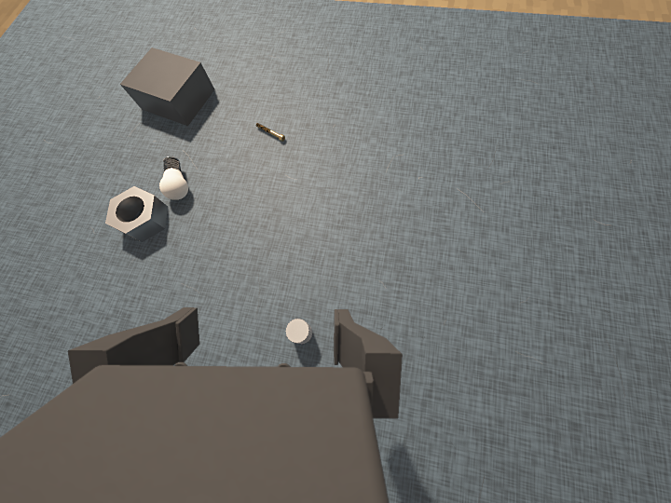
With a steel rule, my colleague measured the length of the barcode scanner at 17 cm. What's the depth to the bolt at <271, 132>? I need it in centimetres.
29
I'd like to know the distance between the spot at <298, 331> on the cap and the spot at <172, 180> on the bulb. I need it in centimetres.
17
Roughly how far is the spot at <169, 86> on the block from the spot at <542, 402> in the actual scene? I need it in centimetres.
40
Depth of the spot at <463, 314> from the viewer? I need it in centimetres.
23
